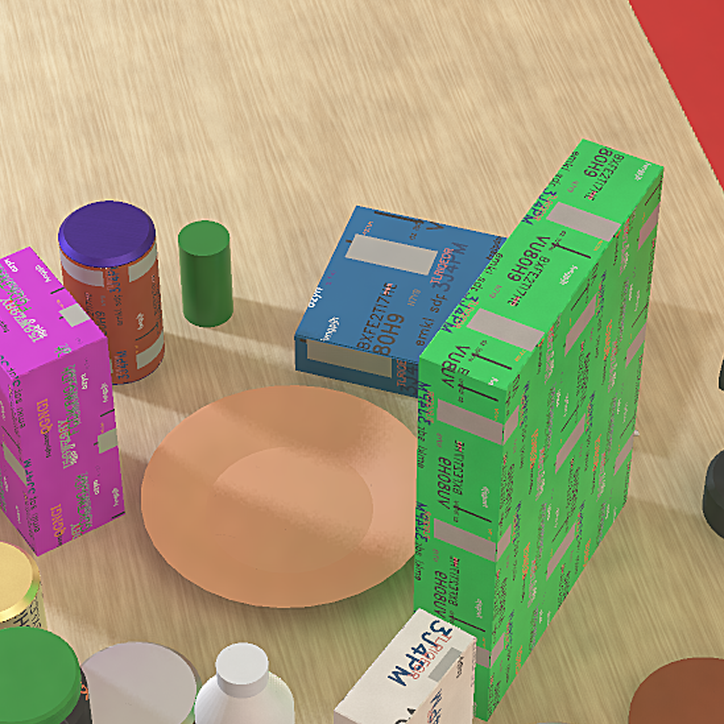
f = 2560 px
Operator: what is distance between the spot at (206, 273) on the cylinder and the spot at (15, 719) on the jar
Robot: The distance is about 48cm.
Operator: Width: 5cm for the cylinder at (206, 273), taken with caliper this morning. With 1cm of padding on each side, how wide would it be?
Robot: It works out to 7cm.
